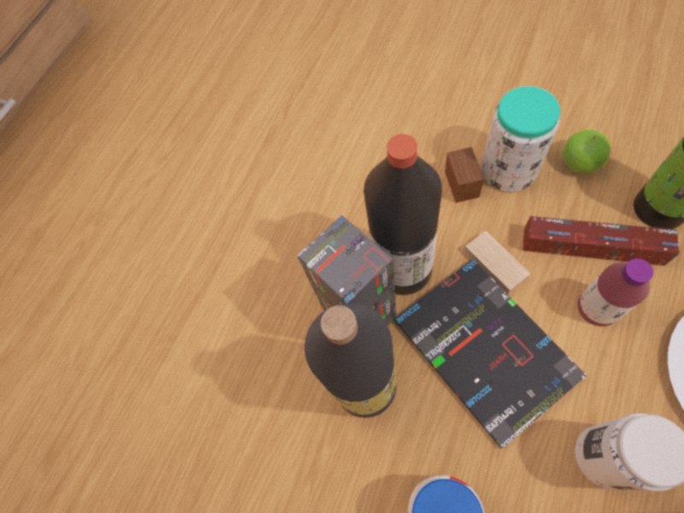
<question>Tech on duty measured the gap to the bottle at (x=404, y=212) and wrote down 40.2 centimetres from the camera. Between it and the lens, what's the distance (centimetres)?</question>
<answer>40.2</answer>
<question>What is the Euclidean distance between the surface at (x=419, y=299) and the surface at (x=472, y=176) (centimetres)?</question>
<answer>15.5</answer>
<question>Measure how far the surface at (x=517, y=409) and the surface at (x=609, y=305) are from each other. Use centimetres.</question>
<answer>13.4</answer>
